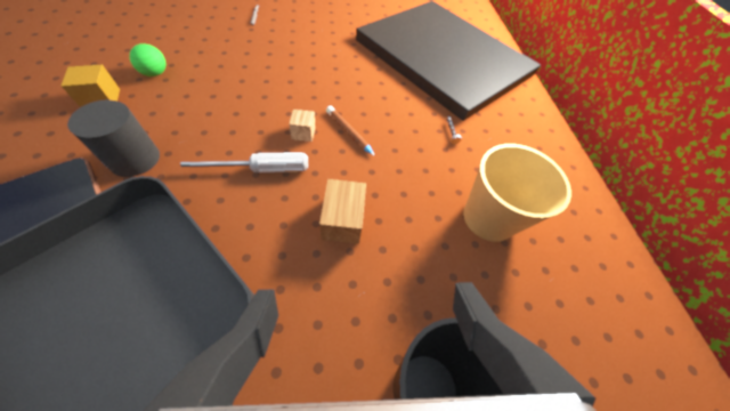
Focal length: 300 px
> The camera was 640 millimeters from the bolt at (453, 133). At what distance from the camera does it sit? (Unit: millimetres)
640 millimeters
